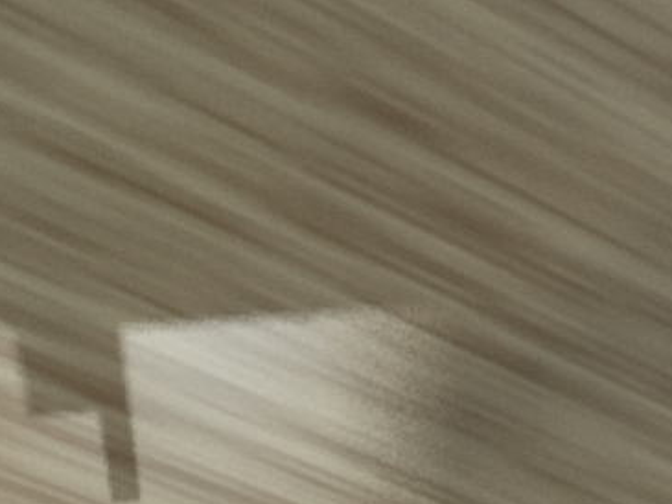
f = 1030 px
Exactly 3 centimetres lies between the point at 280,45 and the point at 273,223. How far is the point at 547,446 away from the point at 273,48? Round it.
I get 9 centimetres.
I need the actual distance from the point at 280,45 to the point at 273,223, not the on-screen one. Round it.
3 centimetres
